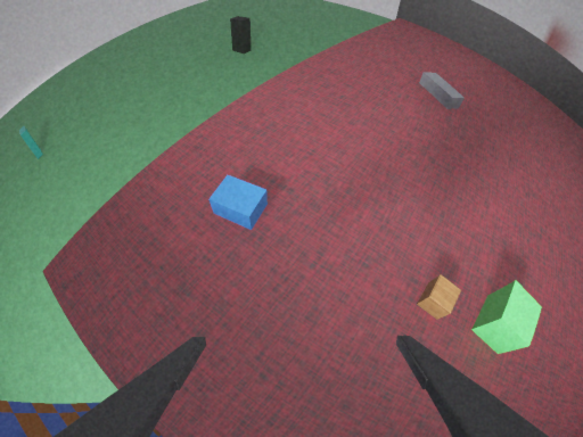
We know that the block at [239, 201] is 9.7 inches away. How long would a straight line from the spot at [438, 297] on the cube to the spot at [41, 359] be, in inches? 64.9 inches.
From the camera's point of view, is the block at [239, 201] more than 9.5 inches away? Yes.
